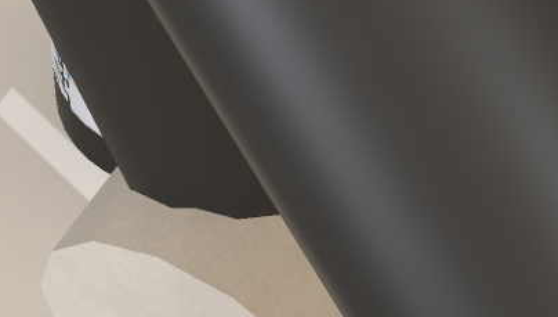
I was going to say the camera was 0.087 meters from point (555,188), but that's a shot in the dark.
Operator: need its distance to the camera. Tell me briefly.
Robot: Its depth is about 0.342 meters.
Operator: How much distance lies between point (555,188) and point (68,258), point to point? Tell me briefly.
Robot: Straight line: 0.183 meters.
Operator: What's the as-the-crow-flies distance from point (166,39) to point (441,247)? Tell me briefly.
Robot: That's roughly 0.131 meters.
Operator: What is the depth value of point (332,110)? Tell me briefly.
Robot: Roughly 0.344 meters from the viewpoint.
